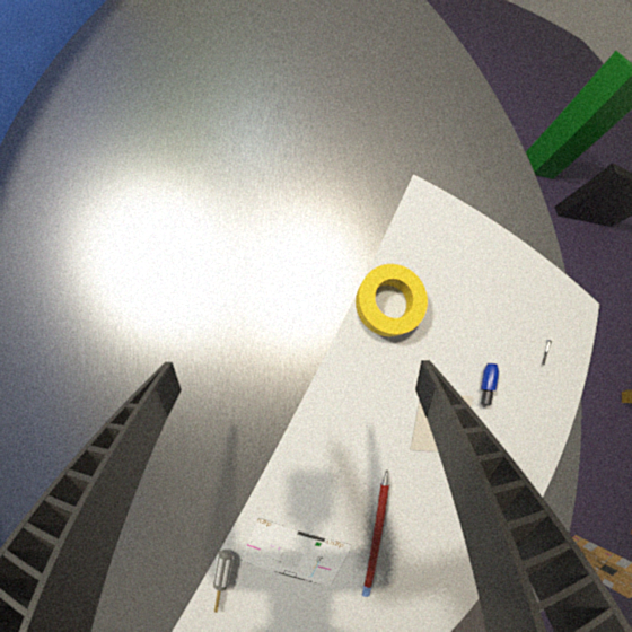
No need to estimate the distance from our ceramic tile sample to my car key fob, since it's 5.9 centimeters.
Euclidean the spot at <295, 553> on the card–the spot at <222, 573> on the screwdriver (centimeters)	6.9
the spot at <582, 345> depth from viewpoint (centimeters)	25.5
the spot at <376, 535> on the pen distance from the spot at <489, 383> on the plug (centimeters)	16.4
